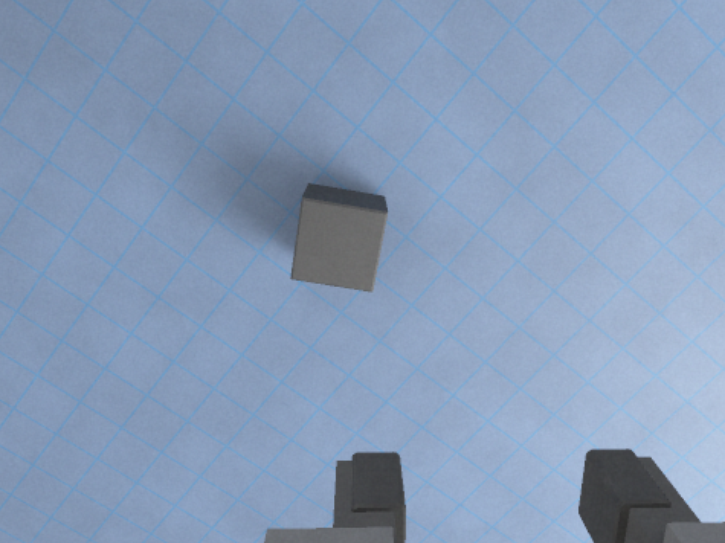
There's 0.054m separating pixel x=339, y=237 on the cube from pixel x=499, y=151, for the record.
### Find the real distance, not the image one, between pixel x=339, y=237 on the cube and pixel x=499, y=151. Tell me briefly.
The answer is 0.054m.

